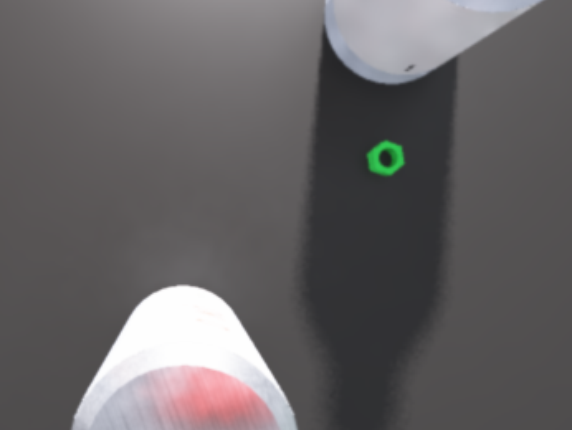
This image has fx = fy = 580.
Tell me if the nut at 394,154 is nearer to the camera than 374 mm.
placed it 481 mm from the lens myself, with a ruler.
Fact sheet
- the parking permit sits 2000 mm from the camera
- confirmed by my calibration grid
no
